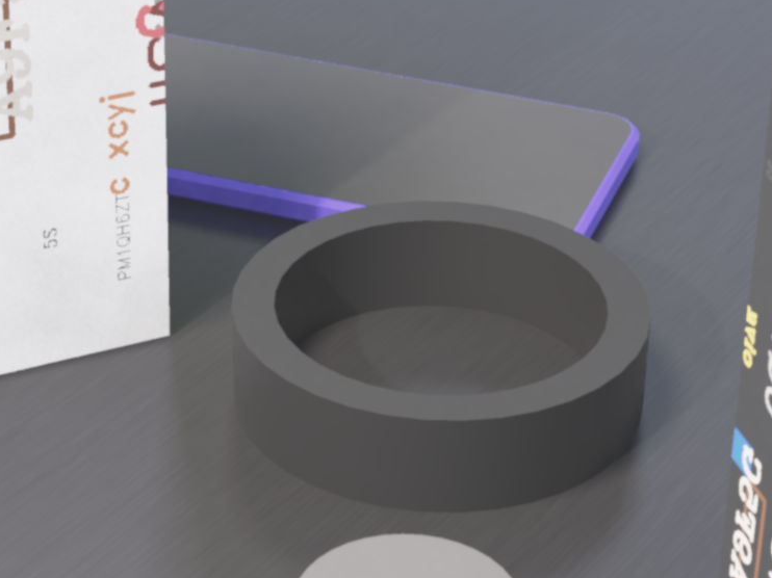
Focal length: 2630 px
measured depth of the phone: 700 mm.
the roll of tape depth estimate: 559 mm.
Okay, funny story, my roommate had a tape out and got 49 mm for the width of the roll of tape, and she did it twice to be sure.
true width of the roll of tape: 49 mm.
